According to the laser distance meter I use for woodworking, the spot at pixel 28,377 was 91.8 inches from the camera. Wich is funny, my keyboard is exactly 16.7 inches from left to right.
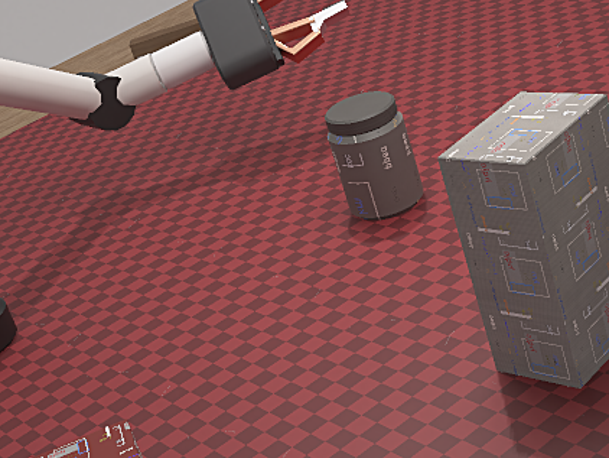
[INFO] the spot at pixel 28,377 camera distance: 91.8 inches
